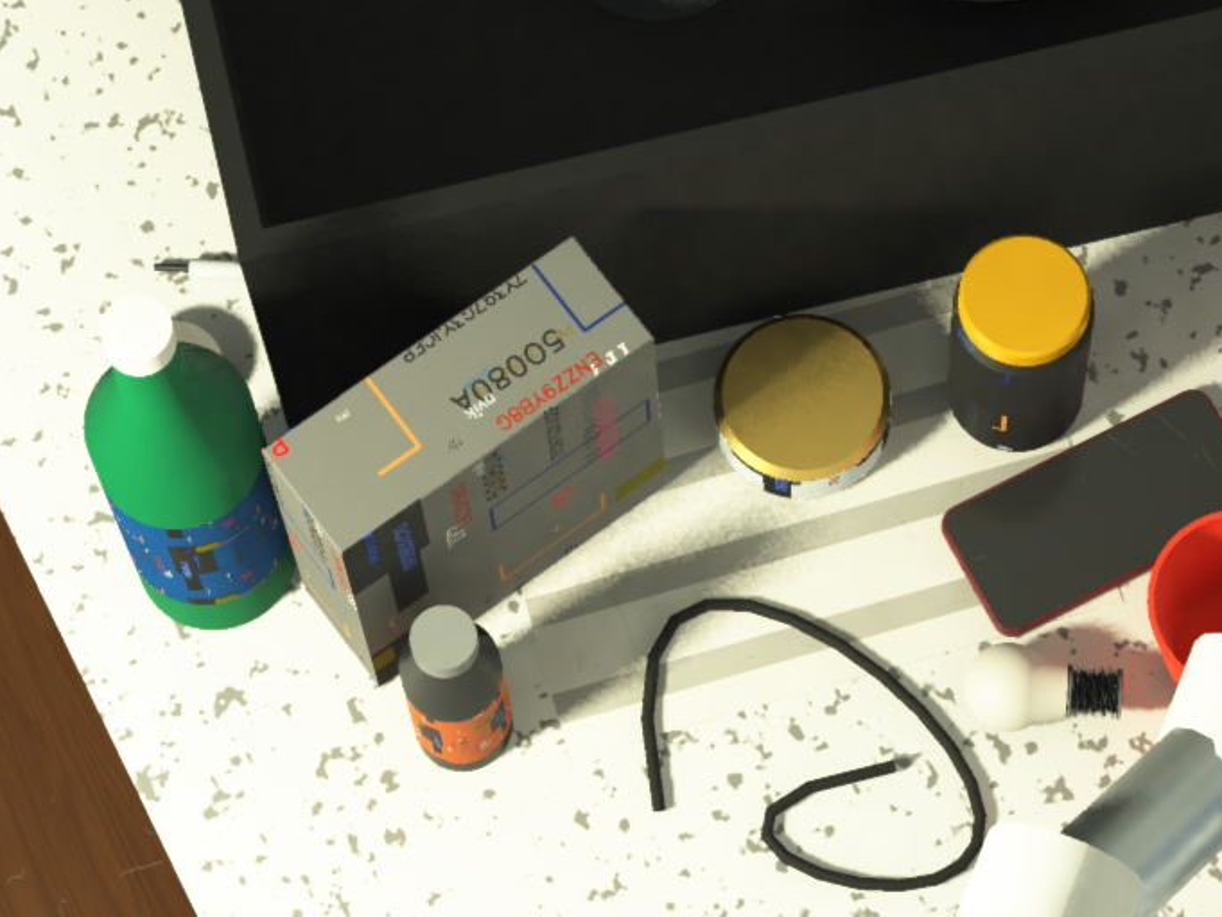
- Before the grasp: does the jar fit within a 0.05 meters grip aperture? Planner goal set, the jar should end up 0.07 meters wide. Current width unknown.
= No
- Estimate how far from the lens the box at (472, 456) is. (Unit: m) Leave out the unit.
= 2.17
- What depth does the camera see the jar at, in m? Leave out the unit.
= 2.27
